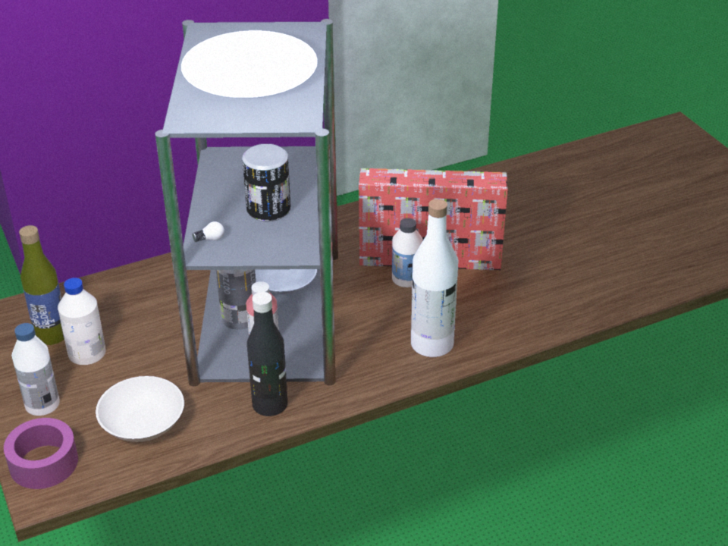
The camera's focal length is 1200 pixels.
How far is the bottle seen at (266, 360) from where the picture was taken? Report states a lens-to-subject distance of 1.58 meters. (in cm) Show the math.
Depth = 158.0 cm (as stated)
No estimate is needed, so the answer is 158.0 cm.
